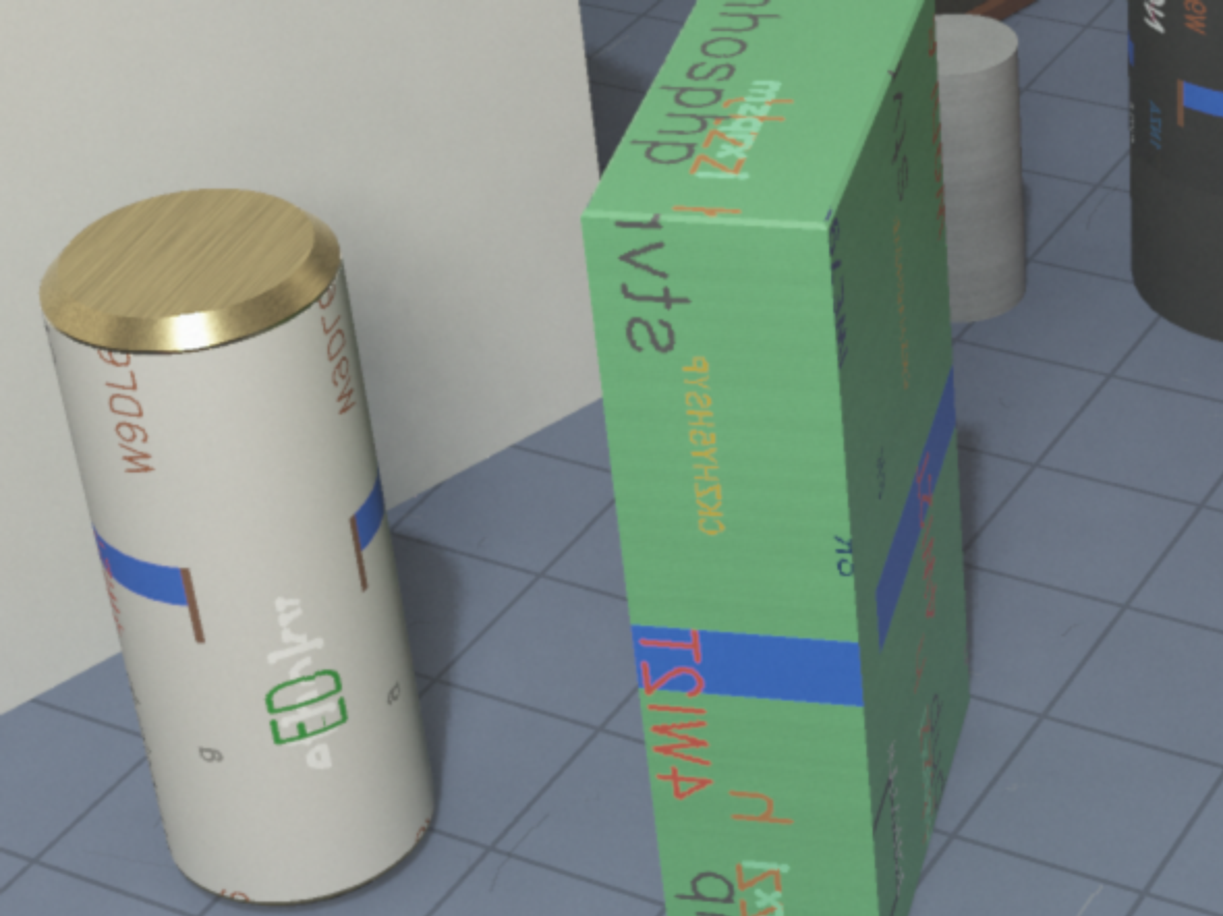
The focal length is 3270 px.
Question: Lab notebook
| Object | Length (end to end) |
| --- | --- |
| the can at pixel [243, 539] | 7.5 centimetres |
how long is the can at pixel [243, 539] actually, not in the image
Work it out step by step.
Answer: True size: about 7.5 cm (from the question)
There's nothing to calculate: the length is 7.5 cm.
